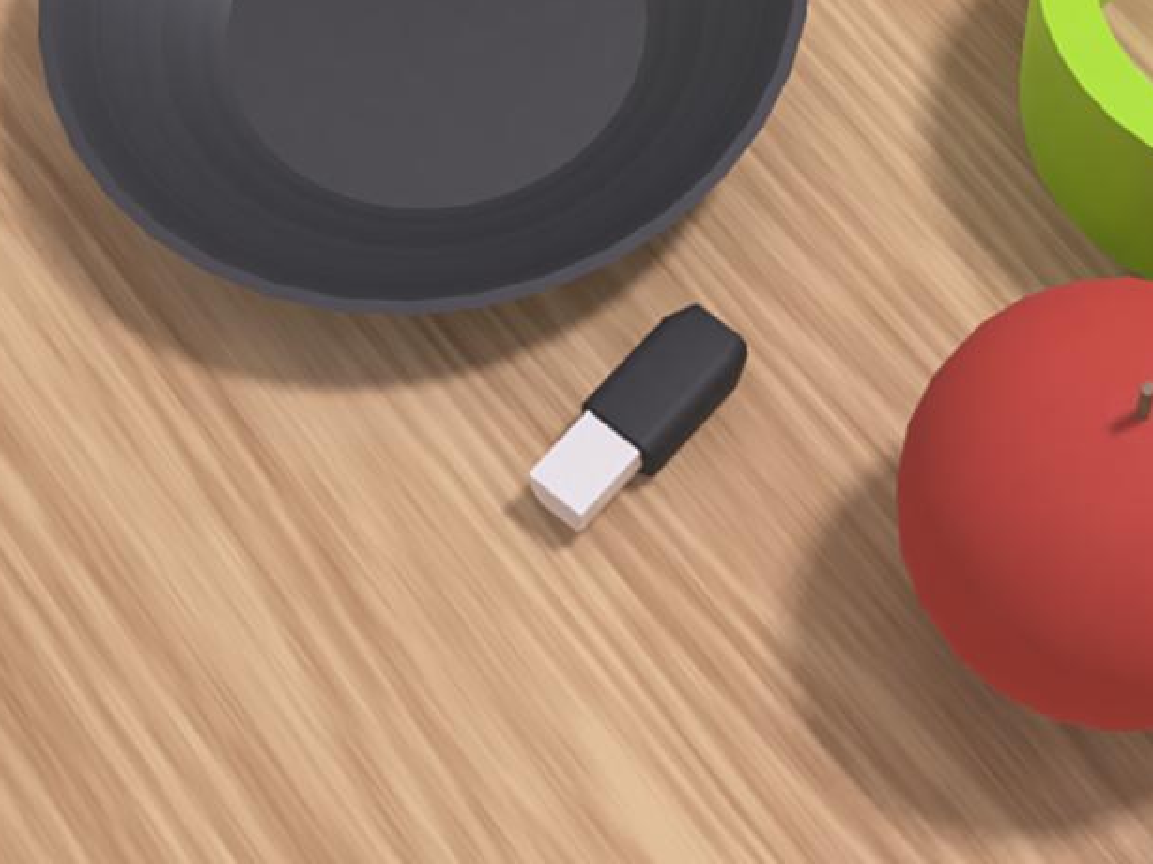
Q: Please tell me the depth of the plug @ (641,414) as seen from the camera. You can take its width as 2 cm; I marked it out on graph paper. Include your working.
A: Actual span ≈ 2.0 cm (from the question)
Opposite edges: (603, 384), (675, 451)
Apparent span = √((675 − 603)² + (451 − 384)²) = 98 px
Focal length ≈ 2750 px
Distance = focal length × actual span ÷ apparent span = 2750 × 2.0 ÷ 98 = 56.1 cm
